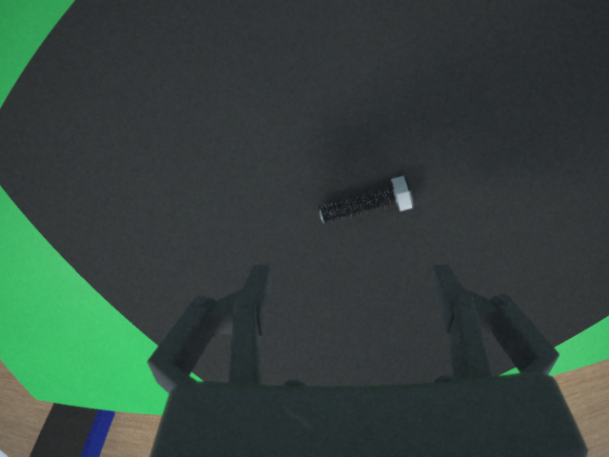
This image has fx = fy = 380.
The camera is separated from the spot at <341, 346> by 24 cm.
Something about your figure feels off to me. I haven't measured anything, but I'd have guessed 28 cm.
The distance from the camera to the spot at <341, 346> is 24 cm.
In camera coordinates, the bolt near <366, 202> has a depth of 18 cm.
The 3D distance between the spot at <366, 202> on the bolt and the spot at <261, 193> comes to 5 cm.
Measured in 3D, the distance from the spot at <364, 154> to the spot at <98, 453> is 224 cm.
